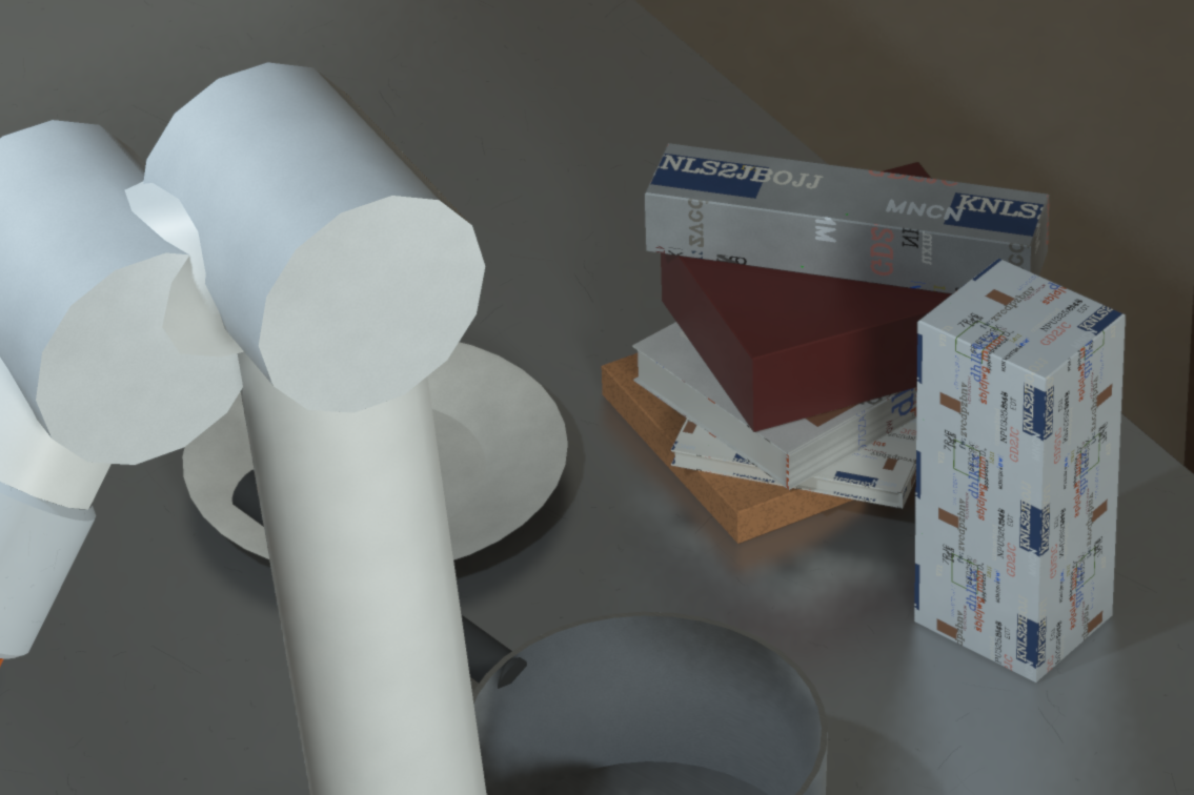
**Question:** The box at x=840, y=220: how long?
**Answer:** Approx. 0.7 feet

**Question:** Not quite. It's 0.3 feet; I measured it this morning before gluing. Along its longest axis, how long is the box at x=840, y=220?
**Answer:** 0.3 feet

